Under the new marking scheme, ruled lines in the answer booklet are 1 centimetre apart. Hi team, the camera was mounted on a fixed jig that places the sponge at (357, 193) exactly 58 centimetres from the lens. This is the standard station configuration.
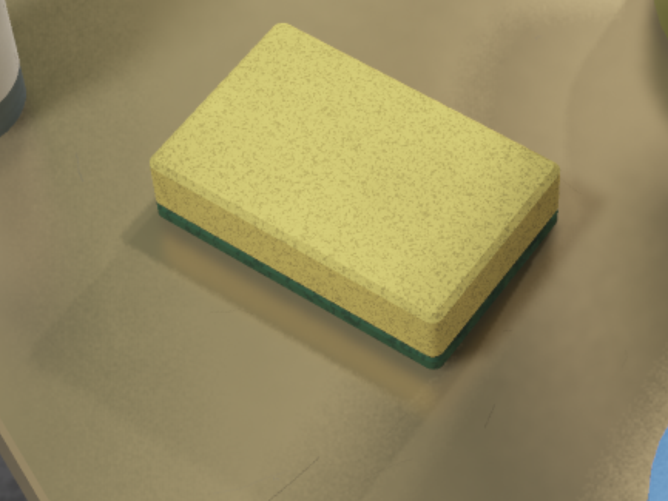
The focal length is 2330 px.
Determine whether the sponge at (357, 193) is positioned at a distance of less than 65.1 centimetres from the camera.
Yes
